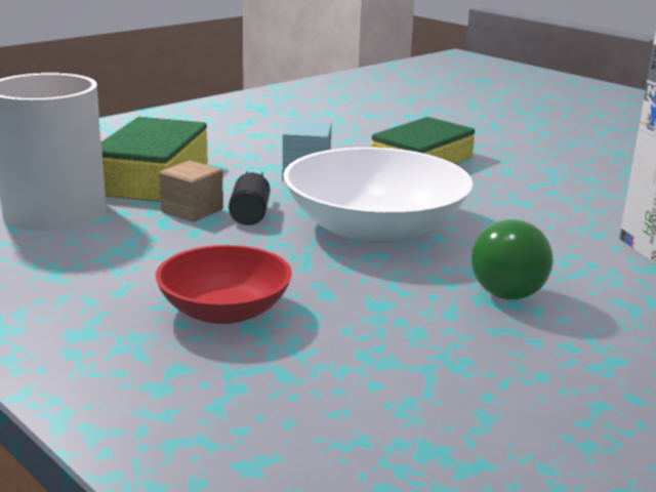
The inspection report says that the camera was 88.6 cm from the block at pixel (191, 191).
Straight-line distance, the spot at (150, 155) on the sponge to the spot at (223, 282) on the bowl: 22.6 cm.
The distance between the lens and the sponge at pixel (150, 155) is 92.7 cm.
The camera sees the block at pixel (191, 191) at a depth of 88.6 cm.
